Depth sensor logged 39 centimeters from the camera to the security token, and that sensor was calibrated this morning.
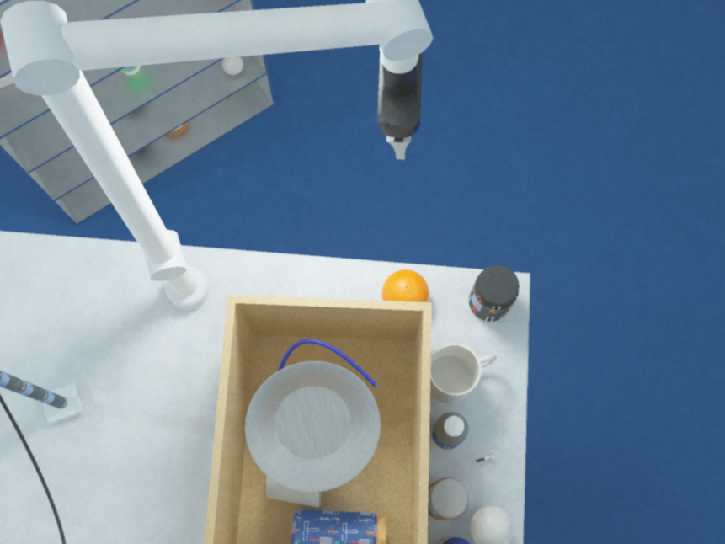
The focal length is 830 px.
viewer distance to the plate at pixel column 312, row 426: 124 centimeters
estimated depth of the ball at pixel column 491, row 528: 128 centimeters
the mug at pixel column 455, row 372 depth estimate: 141 centimeters
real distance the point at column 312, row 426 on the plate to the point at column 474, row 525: 30 centimeters
